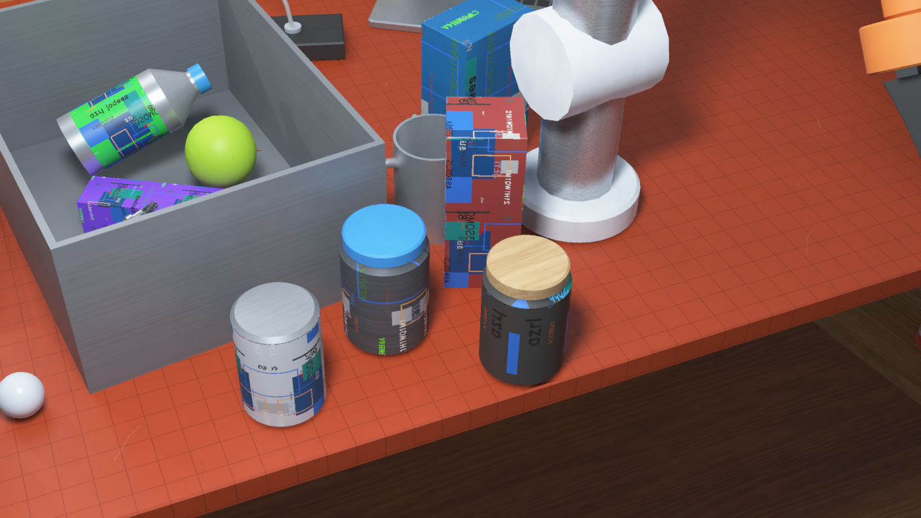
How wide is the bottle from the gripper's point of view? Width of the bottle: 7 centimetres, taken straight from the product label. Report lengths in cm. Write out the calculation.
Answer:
Real size = 7.0 cm, as given
So the width is 7.0 cm.
